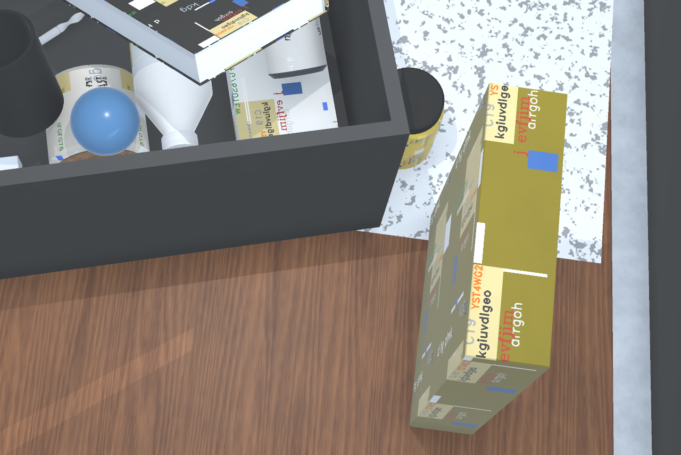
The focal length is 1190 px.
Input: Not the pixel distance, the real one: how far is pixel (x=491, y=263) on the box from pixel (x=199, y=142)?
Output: 40.6 centimetres
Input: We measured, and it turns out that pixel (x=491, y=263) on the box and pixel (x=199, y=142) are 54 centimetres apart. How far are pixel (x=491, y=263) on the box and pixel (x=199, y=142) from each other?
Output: 54 centimetres
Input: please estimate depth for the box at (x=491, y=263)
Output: 105 centimetres
